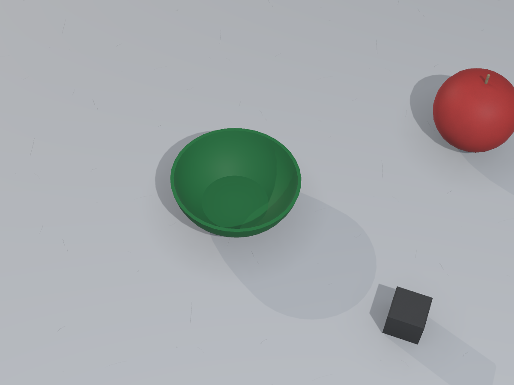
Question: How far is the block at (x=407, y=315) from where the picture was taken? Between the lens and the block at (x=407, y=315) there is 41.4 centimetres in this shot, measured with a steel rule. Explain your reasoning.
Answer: Distance = 41.4 cm (as stated)
No estimate is needed, so the answer is 41.4 cm.
